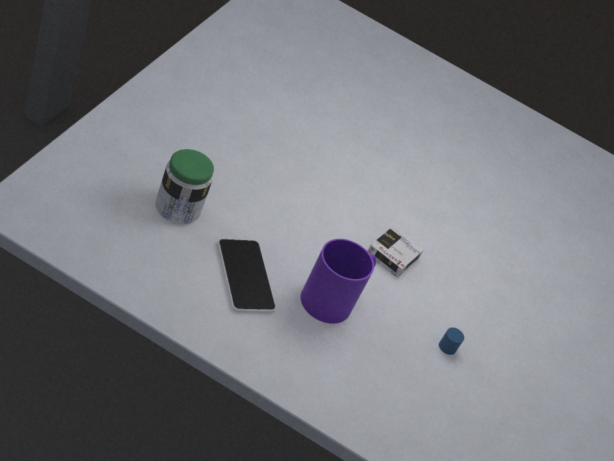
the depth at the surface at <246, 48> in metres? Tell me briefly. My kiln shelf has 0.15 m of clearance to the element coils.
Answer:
Depth: 2.23 m.
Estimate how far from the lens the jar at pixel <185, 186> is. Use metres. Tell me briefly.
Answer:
Its depth is about 1.74 m.
